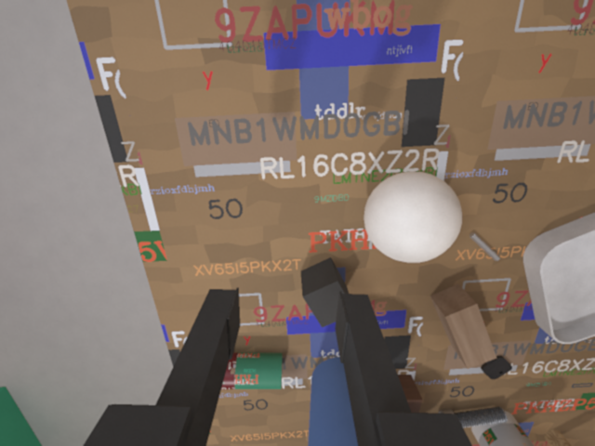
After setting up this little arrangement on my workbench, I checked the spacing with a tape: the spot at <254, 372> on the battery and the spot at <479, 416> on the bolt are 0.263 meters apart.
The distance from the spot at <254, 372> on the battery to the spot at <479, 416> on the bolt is 0.263 meters.
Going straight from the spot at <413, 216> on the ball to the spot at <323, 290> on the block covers 0.09 meters.
